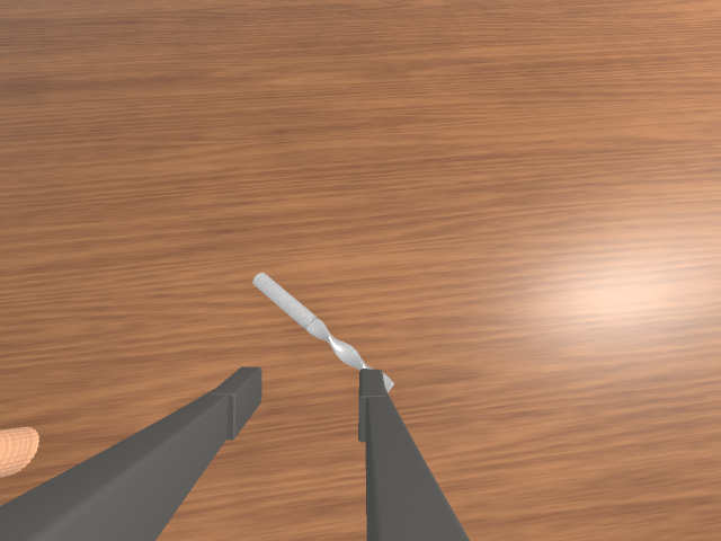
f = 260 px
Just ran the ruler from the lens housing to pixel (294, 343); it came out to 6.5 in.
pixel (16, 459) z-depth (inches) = 5.2
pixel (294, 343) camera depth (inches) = 6.5
